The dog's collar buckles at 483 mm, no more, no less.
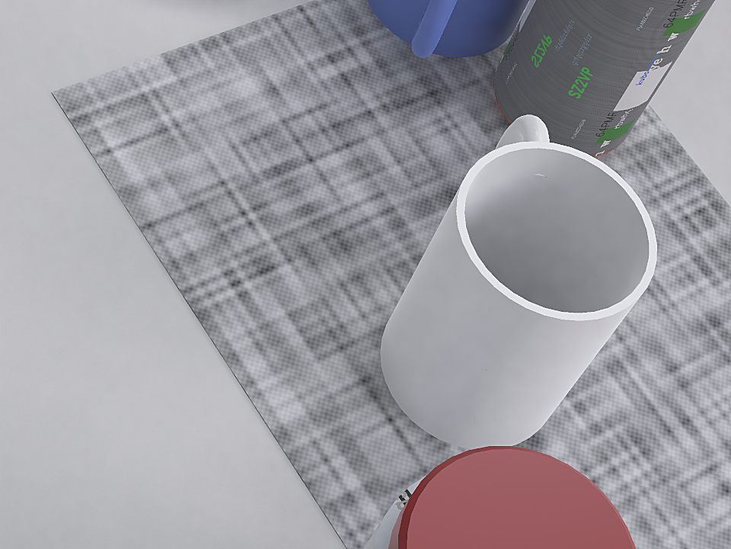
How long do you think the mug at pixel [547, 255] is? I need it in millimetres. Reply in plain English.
It's 125 mm long.

